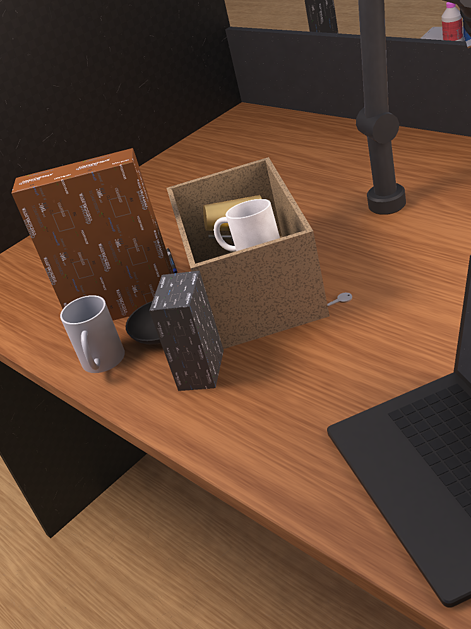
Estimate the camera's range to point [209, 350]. I'd estimate 1.22 meters.
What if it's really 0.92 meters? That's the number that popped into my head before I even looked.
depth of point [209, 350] 1.22 meters from the camera.
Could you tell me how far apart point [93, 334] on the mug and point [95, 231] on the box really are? I get 0.183 meters.
